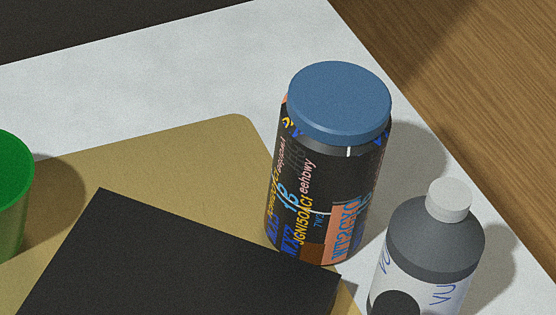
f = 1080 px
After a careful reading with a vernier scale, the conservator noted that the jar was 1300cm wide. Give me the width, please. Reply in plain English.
1300cm can't be right. It looks like about 7.7cm.
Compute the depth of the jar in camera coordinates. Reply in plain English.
75cm from the camera.
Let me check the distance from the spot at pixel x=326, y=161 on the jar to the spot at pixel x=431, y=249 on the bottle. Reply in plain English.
Roughly 9.4cm.
